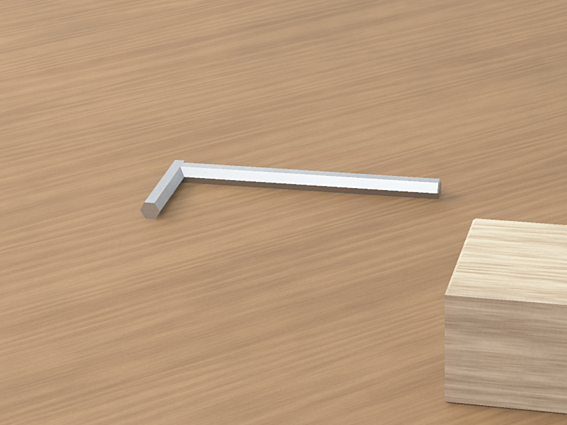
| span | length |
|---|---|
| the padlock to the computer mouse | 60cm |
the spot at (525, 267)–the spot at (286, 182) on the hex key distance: 13.9cm.
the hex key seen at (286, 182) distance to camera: 59.6cm.
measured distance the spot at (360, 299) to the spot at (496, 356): 7.1cm.
